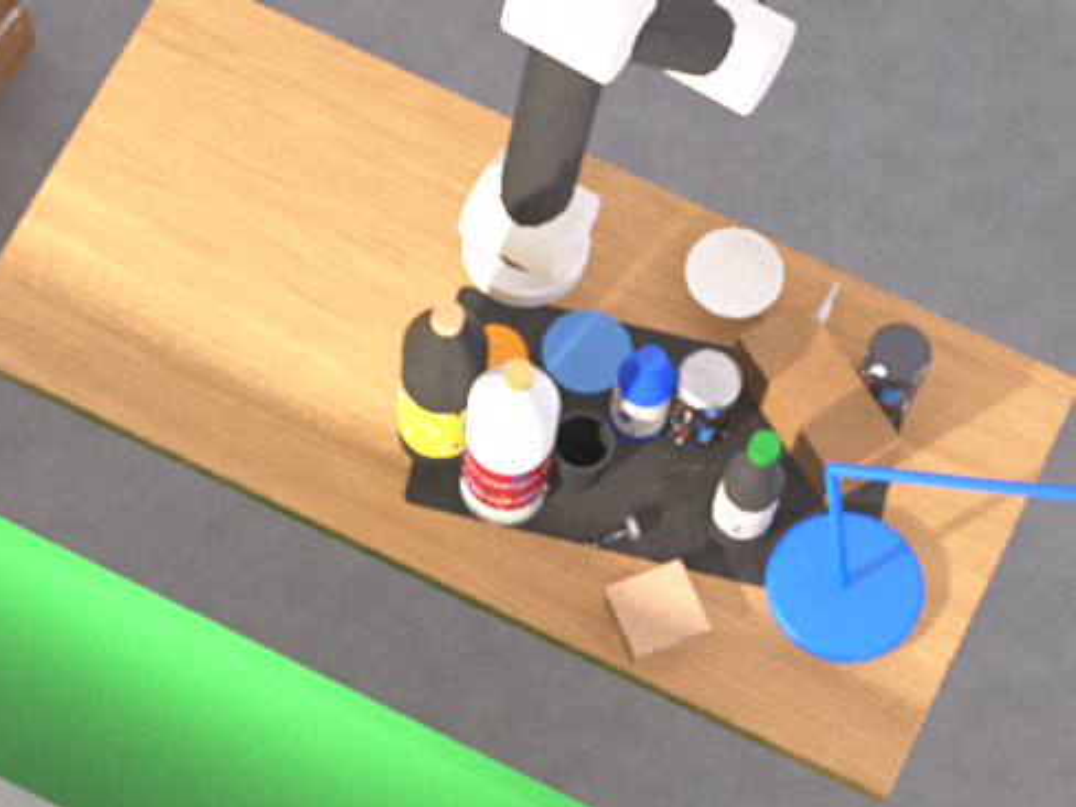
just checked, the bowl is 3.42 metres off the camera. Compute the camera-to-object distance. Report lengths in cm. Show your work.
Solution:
Depth ≈ 342.0 cm (your figure)
Answer: 342.0 cm
